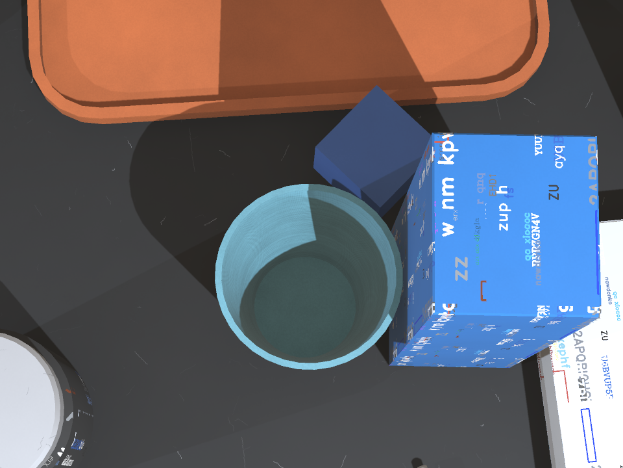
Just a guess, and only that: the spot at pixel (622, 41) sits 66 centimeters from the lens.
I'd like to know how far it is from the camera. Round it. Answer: Approximately 76 centimeters
